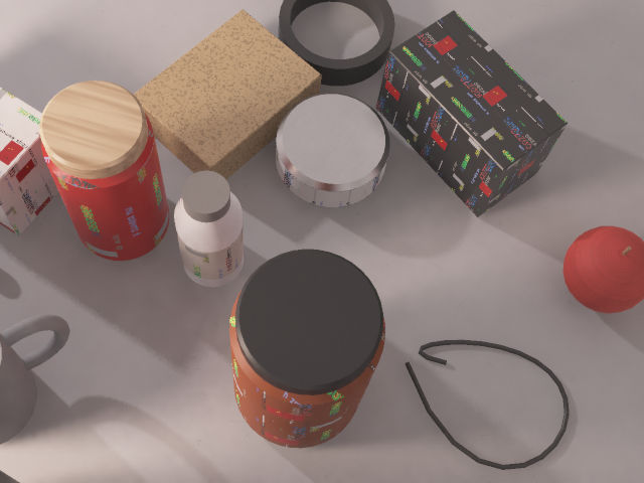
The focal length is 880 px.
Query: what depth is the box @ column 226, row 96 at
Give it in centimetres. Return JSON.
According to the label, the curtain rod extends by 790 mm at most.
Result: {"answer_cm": 66}
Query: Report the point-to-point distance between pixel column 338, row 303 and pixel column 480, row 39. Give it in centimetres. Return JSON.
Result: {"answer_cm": 27}
